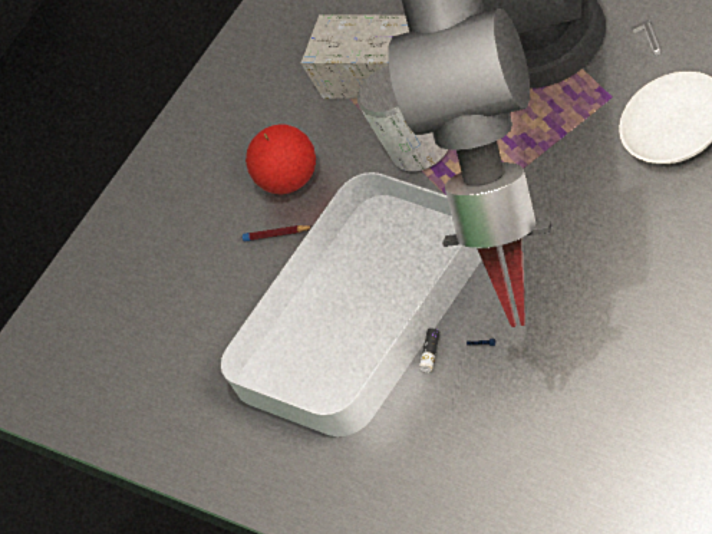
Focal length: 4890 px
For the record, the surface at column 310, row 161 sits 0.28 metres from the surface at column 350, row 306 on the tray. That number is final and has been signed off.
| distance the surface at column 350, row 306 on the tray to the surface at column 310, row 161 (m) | 0.28 |
